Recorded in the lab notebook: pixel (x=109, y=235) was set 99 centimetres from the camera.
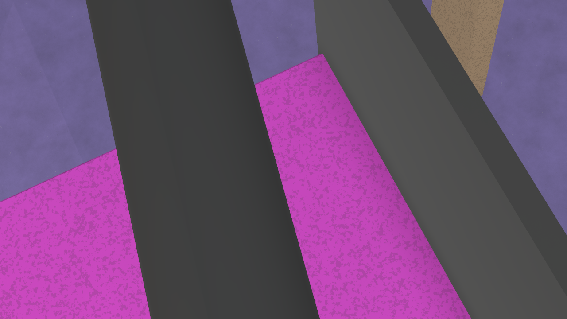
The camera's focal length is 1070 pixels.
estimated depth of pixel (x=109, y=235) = 99 centimetres.
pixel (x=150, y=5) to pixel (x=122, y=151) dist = 6 centimetres.
